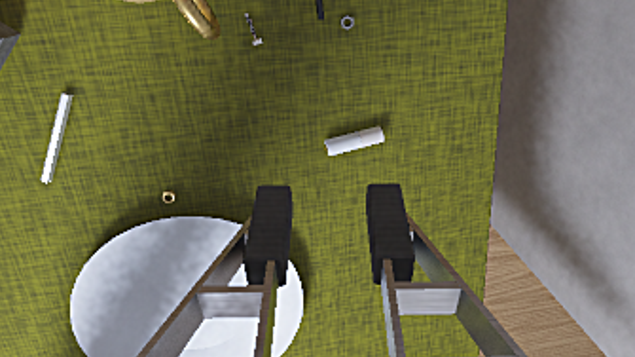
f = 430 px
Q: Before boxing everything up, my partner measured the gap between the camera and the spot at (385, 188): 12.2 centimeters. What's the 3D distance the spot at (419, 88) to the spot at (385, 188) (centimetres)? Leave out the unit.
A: 31.9
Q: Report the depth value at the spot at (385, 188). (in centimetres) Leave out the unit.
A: 12.2
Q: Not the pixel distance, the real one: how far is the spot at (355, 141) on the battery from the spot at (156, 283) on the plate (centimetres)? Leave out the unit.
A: 25.9
